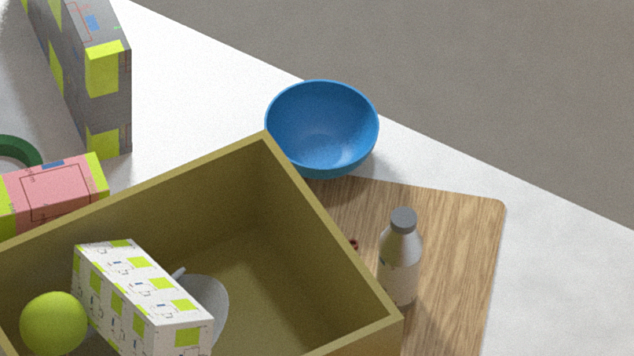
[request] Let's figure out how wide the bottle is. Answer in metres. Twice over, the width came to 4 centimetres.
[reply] 0.04 m
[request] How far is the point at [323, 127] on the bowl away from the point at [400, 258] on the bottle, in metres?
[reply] 0.24 m
